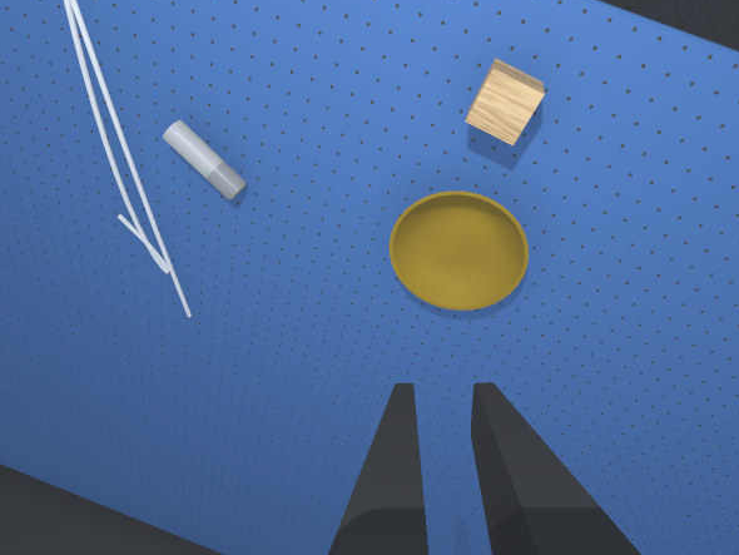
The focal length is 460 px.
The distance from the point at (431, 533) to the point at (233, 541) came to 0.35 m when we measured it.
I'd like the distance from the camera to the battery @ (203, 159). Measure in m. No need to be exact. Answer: Around 0.33 m.
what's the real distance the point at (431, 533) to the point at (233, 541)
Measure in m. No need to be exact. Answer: 0.35 m.
